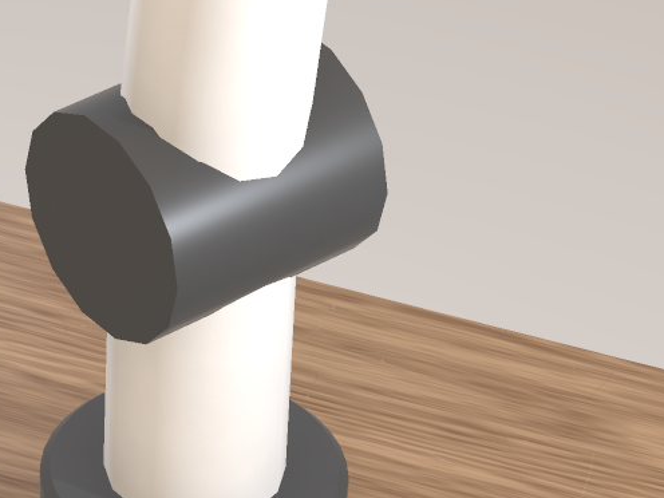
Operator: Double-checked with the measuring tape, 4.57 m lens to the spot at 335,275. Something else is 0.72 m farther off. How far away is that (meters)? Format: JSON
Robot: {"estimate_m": 5.29}
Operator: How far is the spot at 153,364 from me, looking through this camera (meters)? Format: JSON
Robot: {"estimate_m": 2.48}
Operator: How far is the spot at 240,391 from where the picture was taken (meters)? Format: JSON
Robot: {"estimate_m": 2.49}
